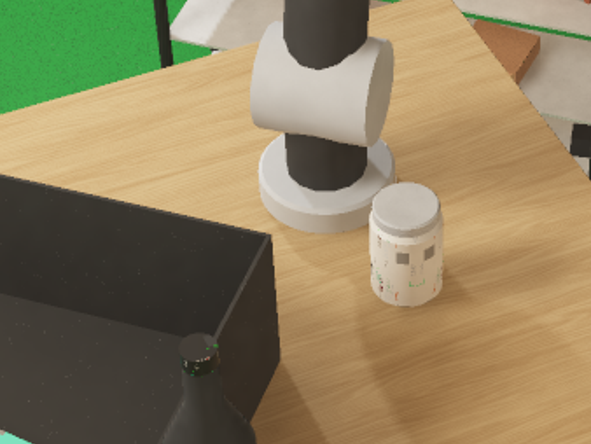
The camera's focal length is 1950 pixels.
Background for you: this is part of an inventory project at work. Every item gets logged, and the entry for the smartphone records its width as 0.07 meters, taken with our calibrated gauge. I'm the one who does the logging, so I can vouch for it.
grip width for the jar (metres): 0.07
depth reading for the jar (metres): 1.87
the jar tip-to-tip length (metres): 0.12
